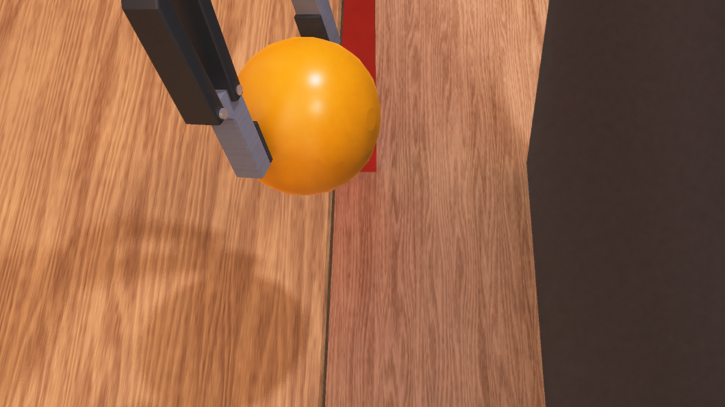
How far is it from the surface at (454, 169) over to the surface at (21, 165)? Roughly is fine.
roughly 1.12 m
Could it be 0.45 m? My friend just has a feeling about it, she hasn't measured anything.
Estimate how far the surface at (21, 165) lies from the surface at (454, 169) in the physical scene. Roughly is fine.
roughly 1.12 m
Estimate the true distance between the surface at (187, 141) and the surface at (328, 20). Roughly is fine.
roughly 0.2 m
